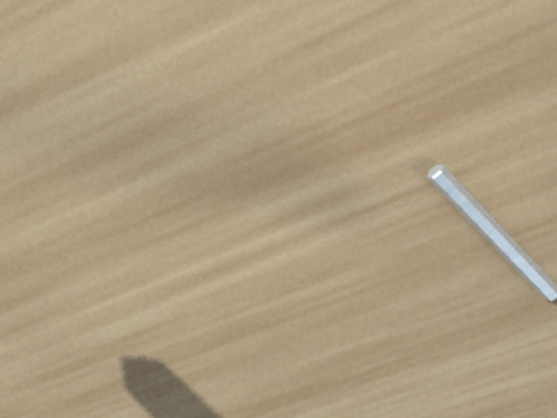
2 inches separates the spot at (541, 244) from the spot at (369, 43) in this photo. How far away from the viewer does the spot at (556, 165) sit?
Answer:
4.4 inches.
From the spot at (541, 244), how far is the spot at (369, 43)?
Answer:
2 inches.
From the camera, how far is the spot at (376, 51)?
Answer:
4 inches.
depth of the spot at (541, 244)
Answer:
4.7 inches.
